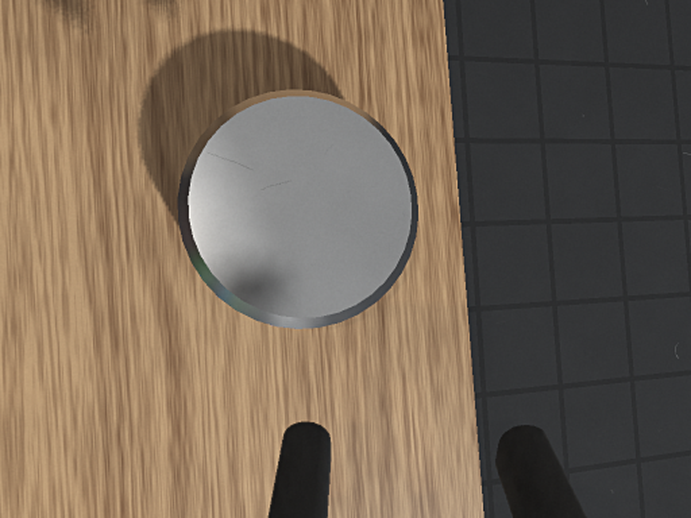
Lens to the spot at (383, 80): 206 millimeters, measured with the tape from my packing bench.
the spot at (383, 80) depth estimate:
206 millimeters
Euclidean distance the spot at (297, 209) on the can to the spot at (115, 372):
96 millimeters
